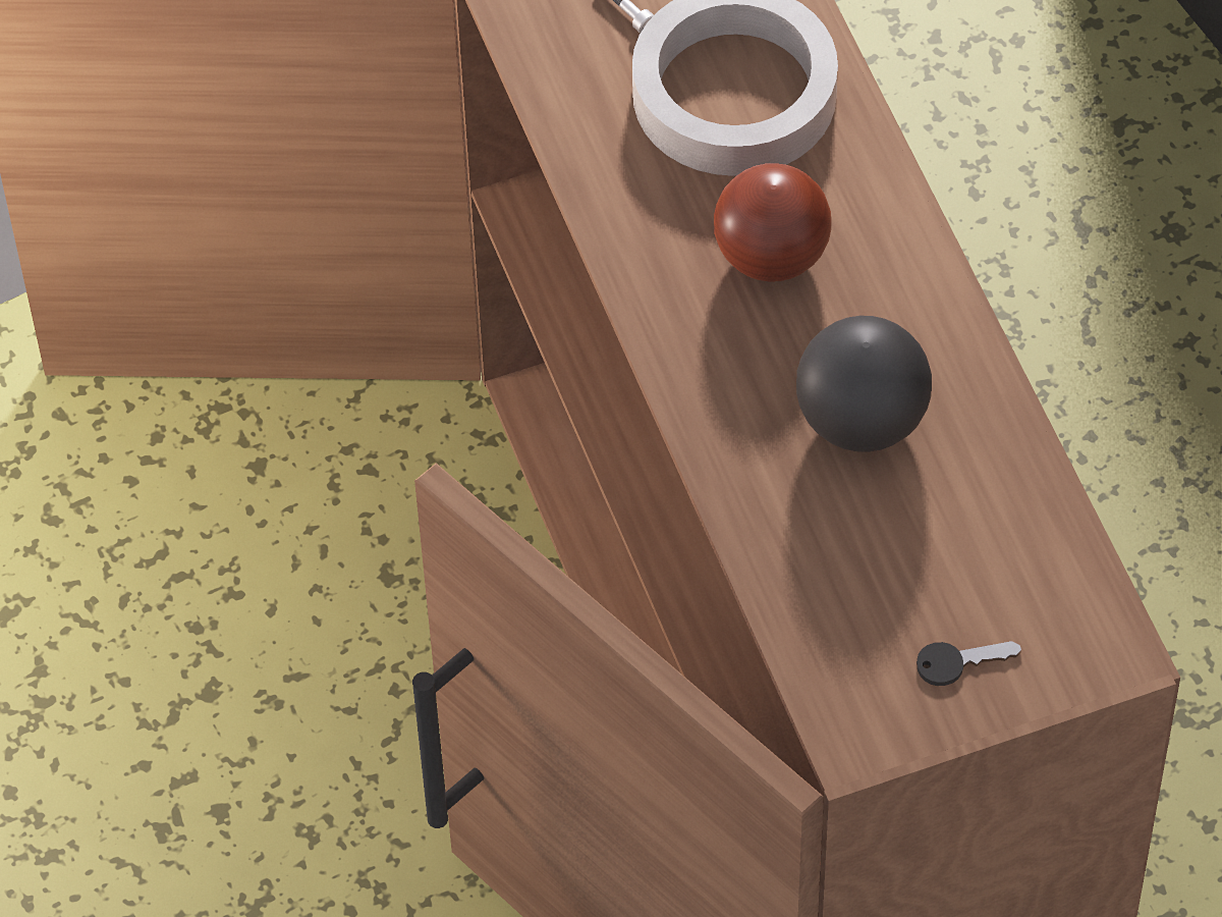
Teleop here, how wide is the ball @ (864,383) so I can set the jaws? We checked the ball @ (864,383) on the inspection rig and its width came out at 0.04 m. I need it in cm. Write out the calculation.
Physical size = 4.0 cm (as stated)
No estimate is needed, so the answer is 4.0 cm.
